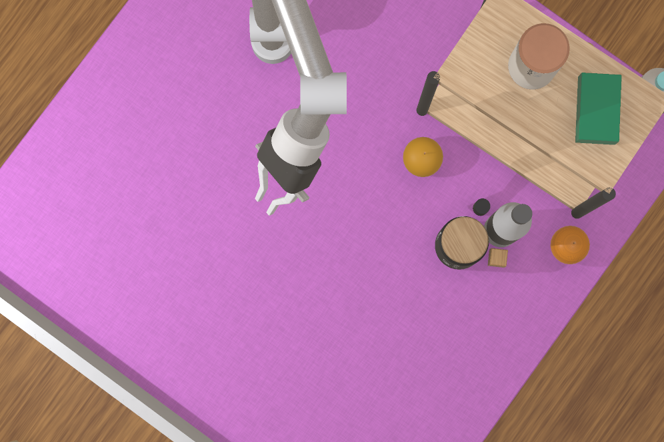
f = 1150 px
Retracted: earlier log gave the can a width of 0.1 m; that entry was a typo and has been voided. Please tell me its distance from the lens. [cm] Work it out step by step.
Physical size ≈ 7.1 cm
Edges: (518, 41), (557, 71)
Apparent size = √((557 − 518)² + (71 − 41)²) = 49 px
Depth = focal length × physical size / apparent size = 1150 × 7.1 / 49 = 166.6 cm
